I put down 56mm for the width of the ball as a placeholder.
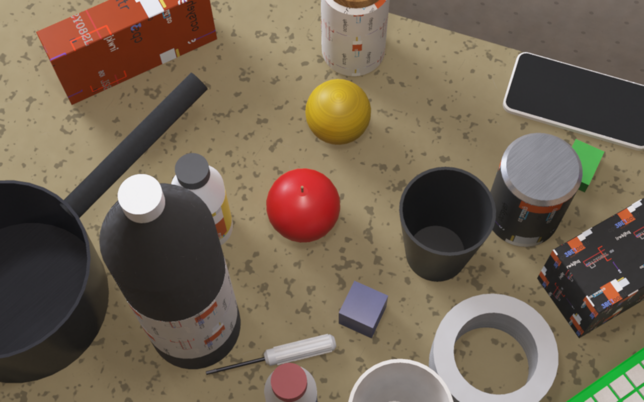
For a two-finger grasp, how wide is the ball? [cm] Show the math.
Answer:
Depth ~ 102.5 cm
Opposite edges: (305, 111), (370, 111)
Size in pixels = 370 - 305 = 65 px
Focal length ~ 1030 px
Physical size = depth * size in pixels / focal length = 102.5 * 65 / 1030 = 6.5 cm
